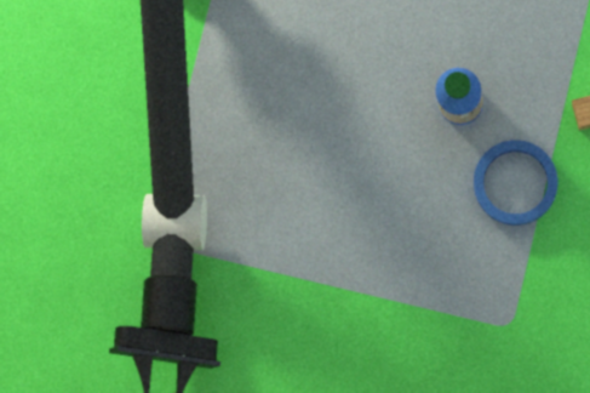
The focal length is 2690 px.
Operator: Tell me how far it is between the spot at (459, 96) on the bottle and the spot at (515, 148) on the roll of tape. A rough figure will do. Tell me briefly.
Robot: Roughly 15 cm in a straight line.
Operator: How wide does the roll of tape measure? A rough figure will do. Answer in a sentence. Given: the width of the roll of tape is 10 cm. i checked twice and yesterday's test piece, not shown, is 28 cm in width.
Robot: You said it's 10 cm.
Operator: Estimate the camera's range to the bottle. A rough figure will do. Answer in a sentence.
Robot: The camera is 315 cm from the bottle.
